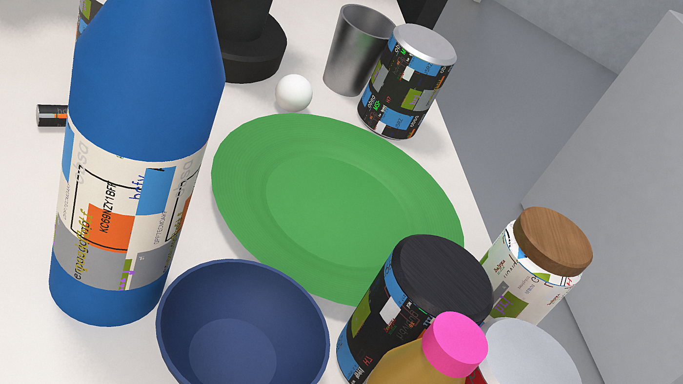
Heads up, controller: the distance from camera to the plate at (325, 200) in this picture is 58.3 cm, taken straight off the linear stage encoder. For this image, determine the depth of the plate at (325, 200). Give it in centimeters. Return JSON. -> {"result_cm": 58.3}
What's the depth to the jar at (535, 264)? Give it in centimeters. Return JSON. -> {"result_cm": 47.8}
